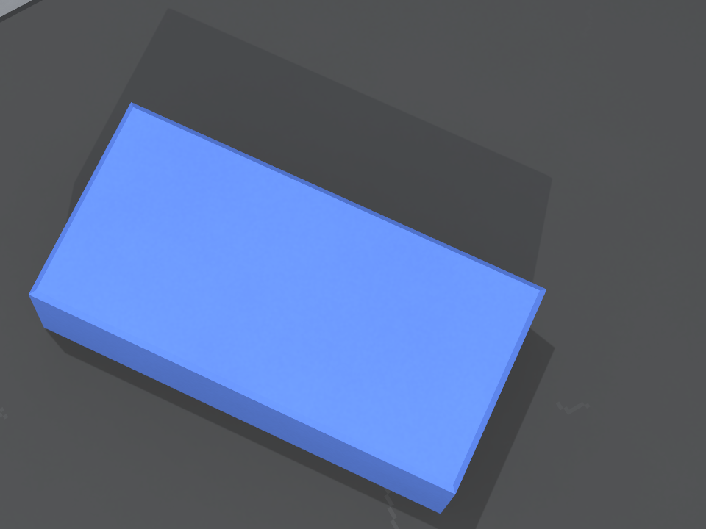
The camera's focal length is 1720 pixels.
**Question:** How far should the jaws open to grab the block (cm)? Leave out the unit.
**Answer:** 4.4

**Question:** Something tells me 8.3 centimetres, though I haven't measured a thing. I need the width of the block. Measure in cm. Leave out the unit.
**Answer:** 4.4

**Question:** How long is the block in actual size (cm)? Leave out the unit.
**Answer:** 8

